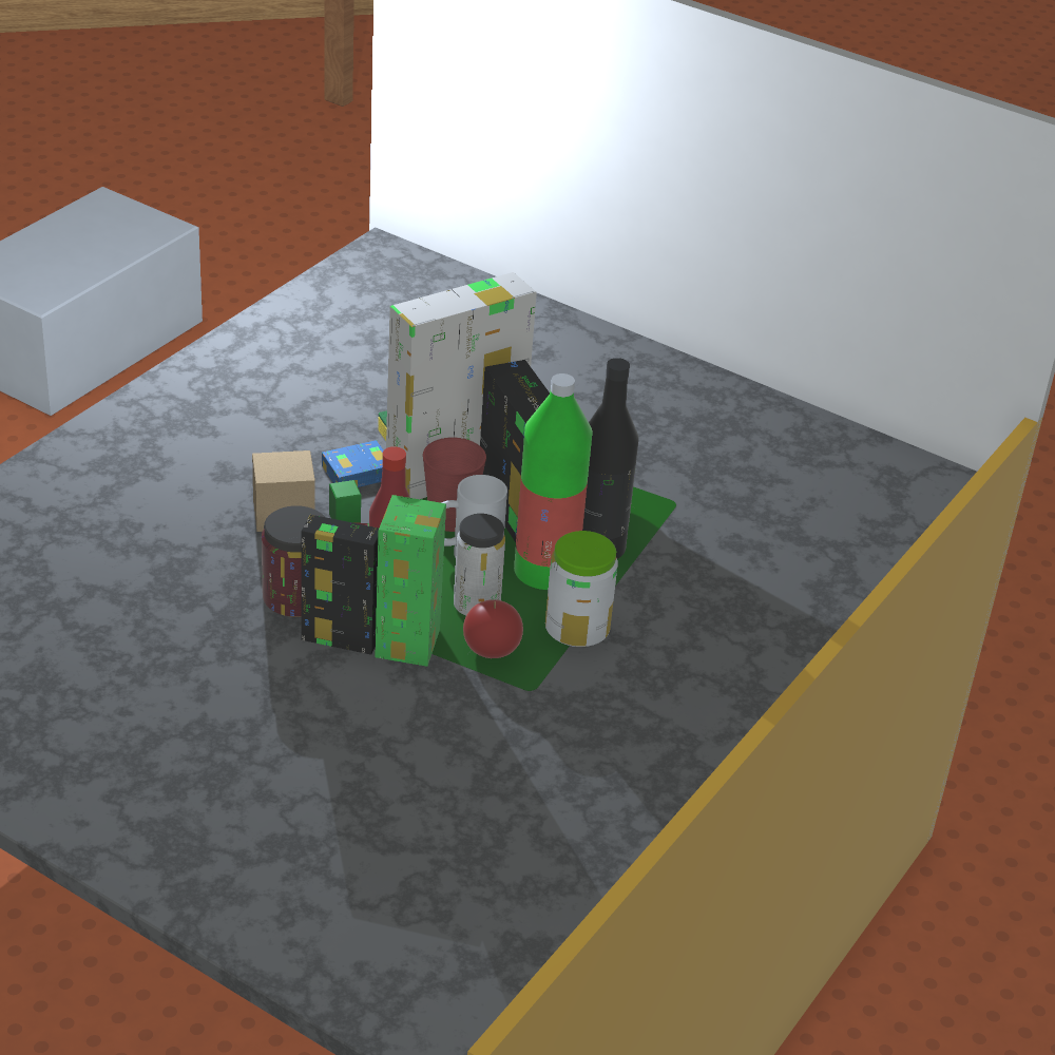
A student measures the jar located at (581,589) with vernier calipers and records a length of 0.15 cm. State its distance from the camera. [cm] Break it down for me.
0.15 cm can't be right, so I'll go by the picture.
Physical size ~ 15.2 cm
Edges: (575, 646), (587, 531)
Apparent size = sqrt((587 - 575)**2 + (646 - 531)**2) = 116 px
Focal length ~ 2060 px
Depth = focal length * physical size / apparent size = 2060 * 15.2 / 116 = 269.9 cm
